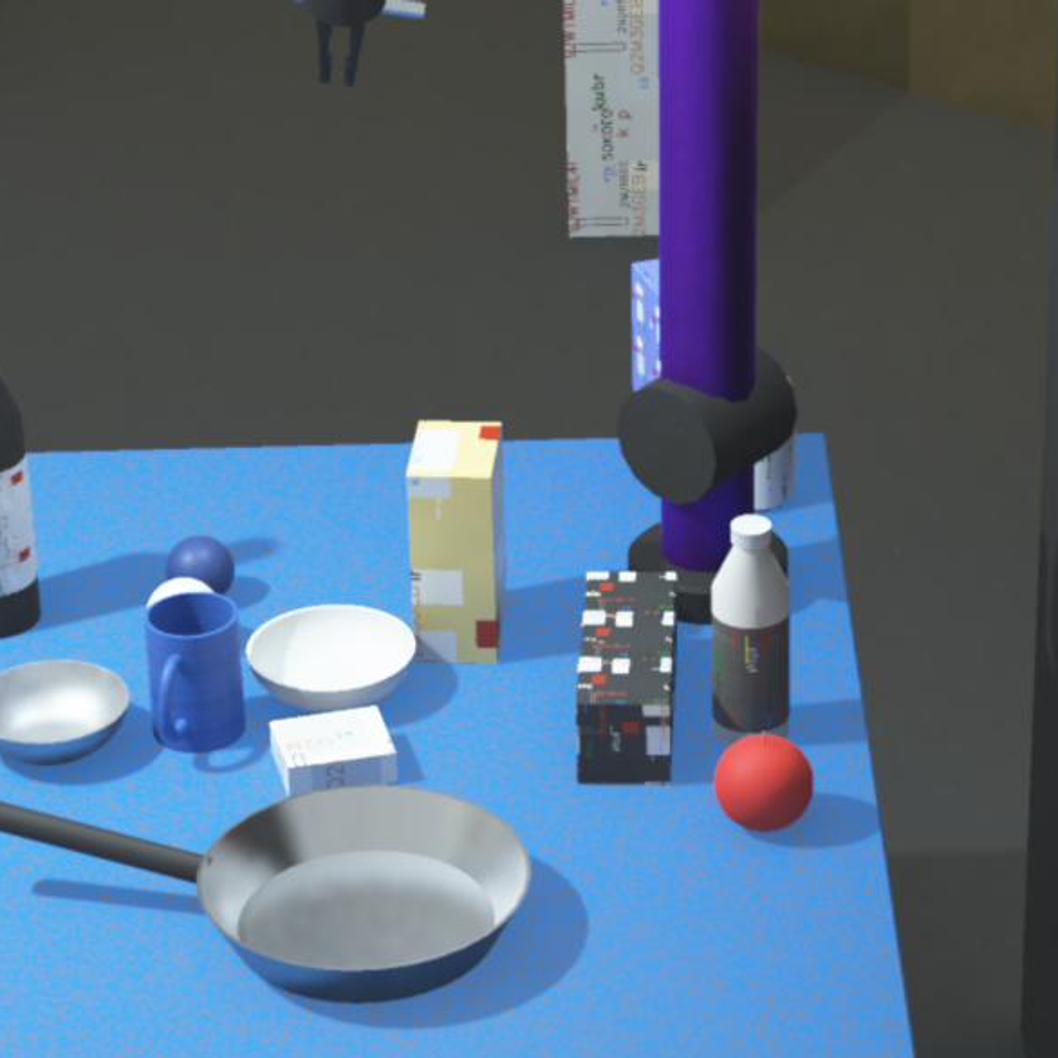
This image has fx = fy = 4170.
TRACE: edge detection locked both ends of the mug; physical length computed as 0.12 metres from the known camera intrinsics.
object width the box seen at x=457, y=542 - 0.07 metres
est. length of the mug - 0.12 metres
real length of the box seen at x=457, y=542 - 0.18 metres
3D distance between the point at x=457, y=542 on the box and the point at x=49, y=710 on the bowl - 0.33 metres
